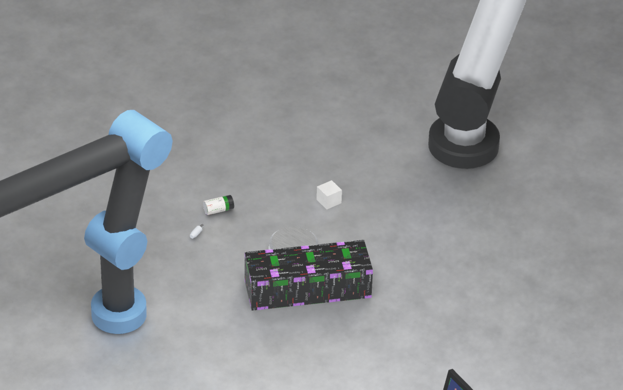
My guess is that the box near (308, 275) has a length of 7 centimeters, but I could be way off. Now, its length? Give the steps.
Depth: about 390.5 cm
Endpoints: (245, 281), (372, 268)
Apparent size = sqrt((372 - 245)^2 + (281 - 268)^2) = 128 px
Focal length: about 2310 px
Real size = depth * apparent size / focal length = 390.5 * 128 / 2310 = 21.6 cm
